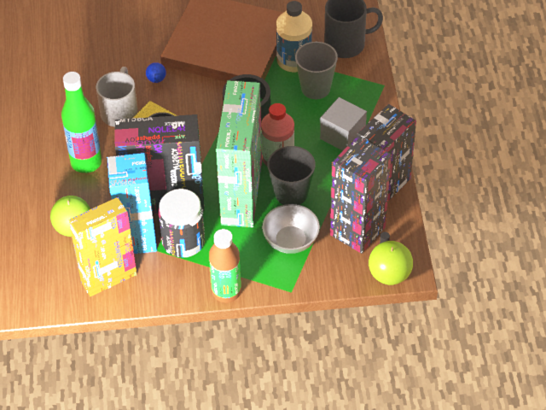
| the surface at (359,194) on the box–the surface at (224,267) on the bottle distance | 0.9 feet |
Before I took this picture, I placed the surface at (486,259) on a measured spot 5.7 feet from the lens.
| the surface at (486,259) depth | 5.7 feet |
